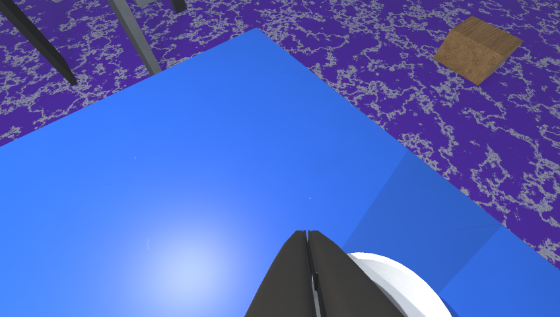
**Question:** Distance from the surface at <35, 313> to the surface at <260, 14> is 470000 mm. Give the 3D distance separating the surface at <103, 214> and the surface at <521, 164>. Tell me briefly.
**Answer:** Around 1659 mm, point to point.

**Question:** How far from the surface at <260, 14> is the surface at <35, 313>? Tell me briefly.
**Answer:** About 2045 mm, going by the photo. Is 470000 mm a typo?

